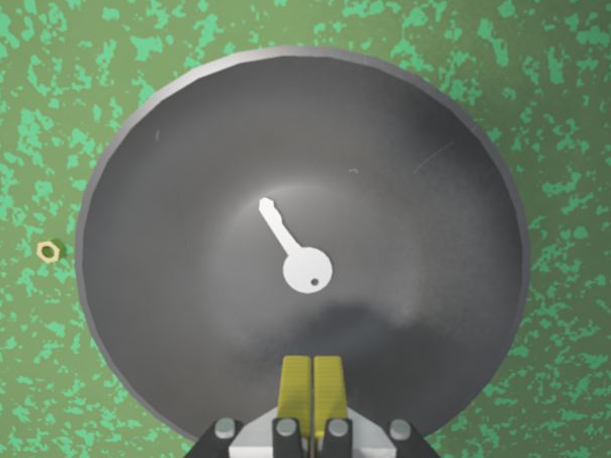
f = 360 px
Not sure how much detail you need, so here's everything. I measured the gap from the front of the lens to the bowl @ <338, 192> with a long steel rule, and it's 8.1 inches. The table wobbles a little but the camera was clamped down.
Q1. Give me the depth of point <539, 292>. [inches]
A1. That's 8.8 inches.

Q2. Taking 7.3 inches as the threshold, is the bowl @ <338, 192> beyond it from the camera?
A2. Yes.

